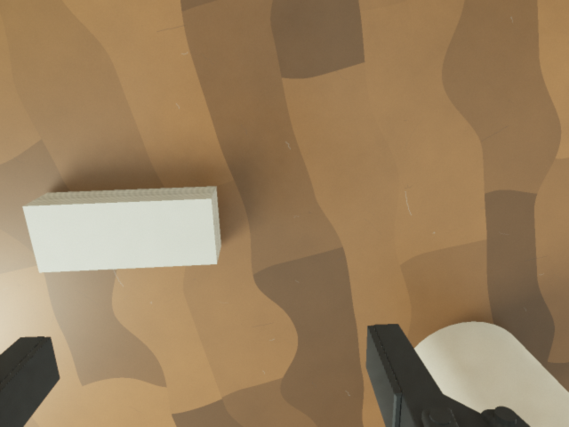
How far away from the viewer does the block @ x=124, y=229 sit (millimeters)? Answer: 198
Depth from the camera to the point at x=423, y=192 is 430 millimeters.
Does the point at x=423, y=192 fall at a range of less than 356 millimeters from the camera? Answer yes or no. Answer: no
